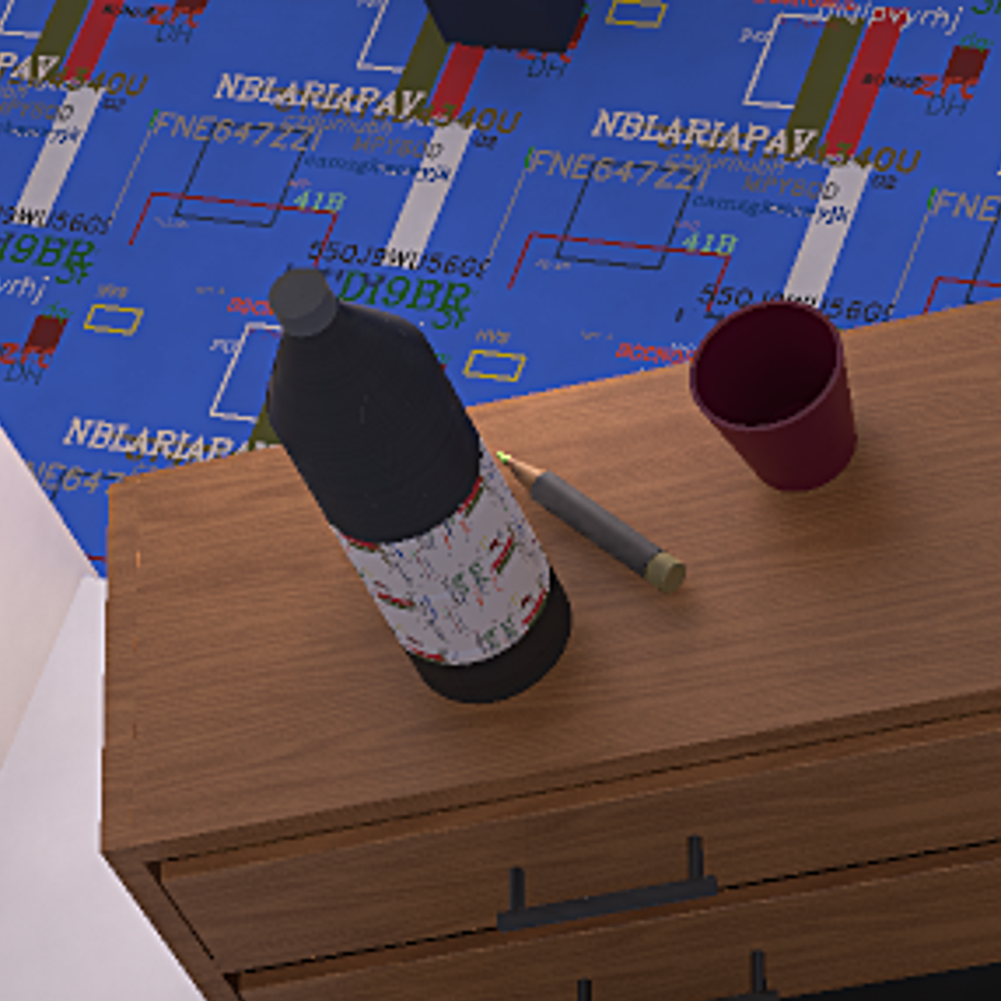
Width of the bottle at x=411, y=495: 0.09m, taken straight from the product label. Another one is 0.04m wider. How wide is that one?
0.13m

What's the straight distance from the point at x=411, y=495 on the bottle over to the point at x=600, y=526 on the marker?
About 0.21m

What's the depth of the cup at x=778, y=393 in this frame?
About 3.26m

